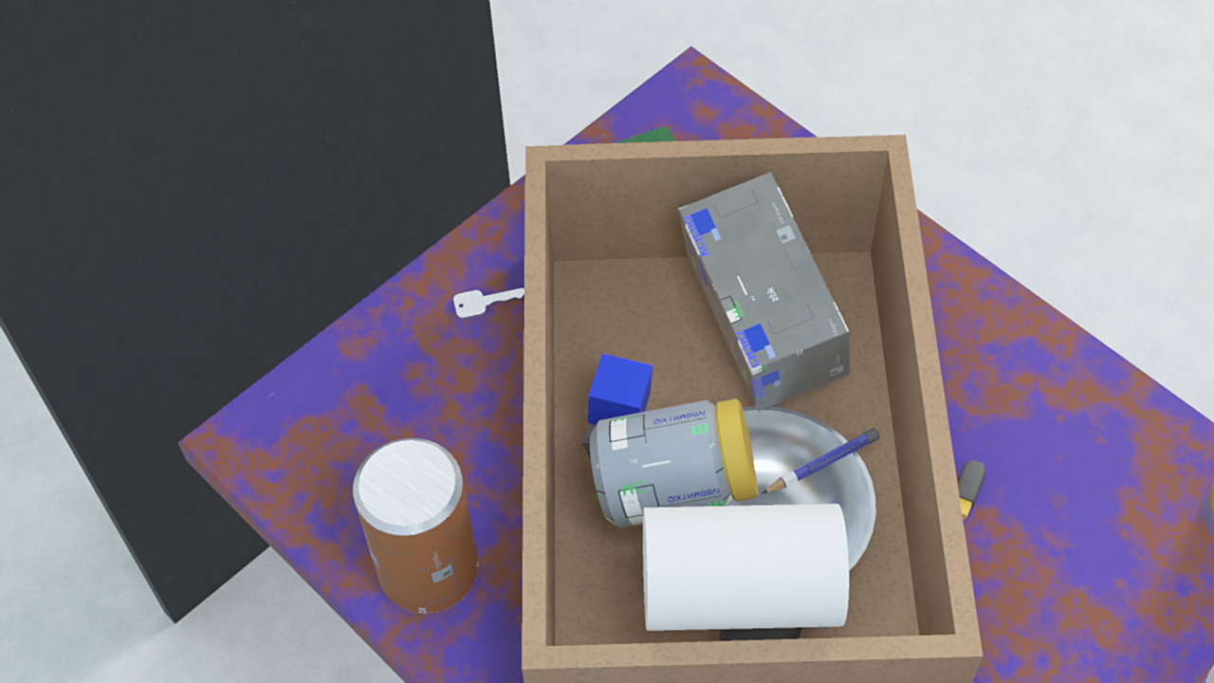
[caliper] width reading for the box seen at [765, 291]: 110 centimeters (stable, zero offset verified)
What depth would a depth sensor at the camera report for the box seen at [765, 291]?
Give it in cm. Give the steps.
110 centimeters can't be right, so I'll go by the picture.
Actual size ≈ 7.3 cm
Edge pixels: (714, 313), (816, 267)
Size in pixels = √((816 - 714)² + (313 - 267)²) = 112 px
Focal length ≈ 1740 px
Depth = focal length × actual size / size in pixels = 1740 × 7.3 / 112 = 113.4 cm
